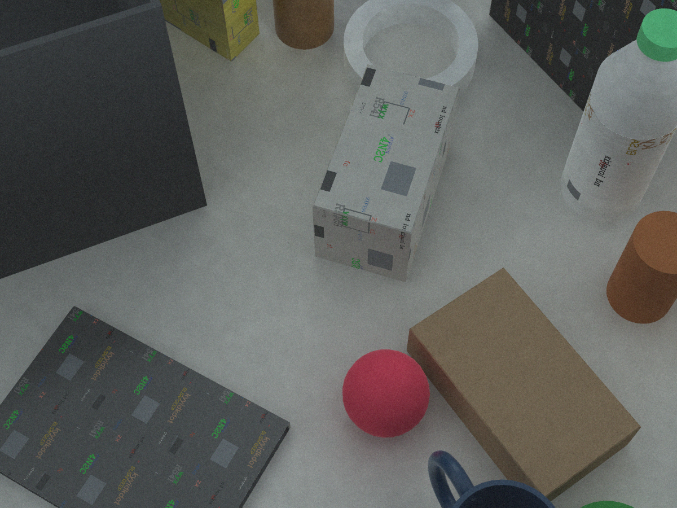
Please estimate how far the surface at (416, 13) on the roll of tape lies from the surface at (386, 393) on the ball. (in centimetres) 34.4 centimetres.
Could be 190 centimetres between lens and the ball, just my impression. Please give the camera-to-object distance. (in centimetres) 65.3 centimetres.
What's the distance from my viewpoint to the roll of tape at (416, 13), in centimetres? 84.9 centimetres.
